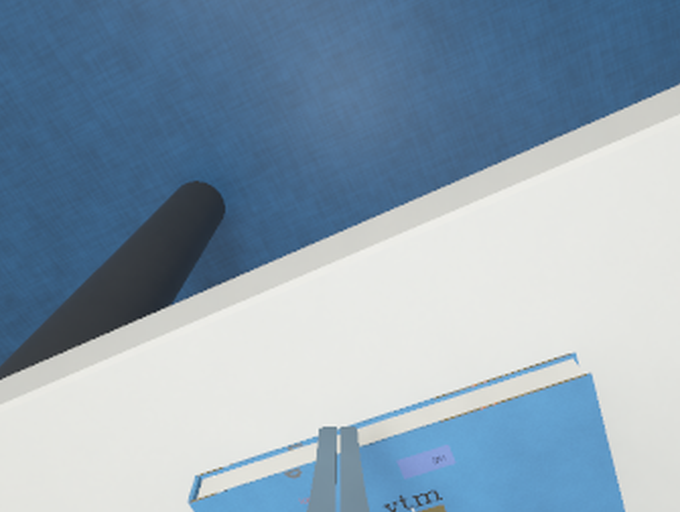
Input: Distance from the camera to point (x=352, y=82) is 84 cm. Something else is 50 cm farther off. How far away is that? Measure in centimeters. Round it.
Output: 134 cm.
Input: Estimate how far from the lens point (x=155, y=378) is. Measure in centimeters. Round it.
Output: About 19 cm.
